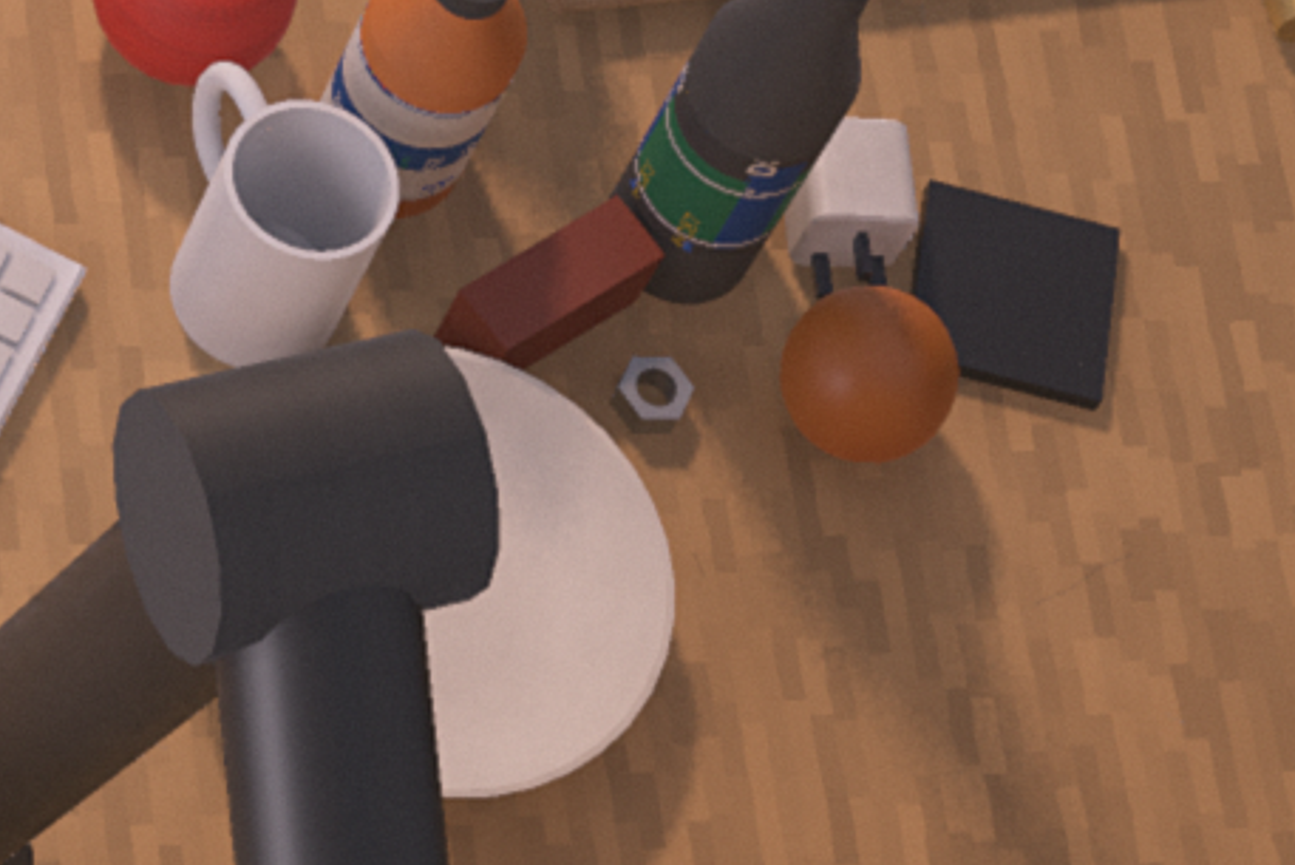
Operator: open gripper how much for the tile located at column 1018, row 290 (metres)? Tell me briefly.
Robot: I'd estimate 0.08 metres.
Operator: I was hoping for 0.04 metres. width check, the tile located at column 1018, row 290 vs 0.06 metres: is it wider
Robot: Yes
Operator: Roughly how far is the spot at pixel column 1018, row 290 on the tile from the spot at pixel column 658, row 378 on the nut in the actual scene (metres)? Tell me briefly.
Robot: Approximately 0.15 metres.
